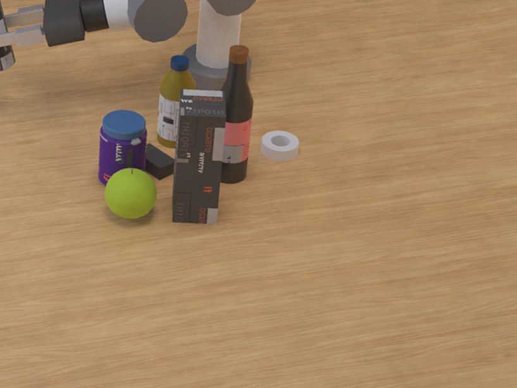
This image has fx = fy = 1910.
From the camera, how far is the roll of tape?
3.13 metres.
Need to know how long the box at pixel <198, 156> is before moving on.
0.21 metres.
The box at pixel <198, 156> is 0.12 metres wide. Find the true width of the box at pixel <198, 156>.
0.12 metres.
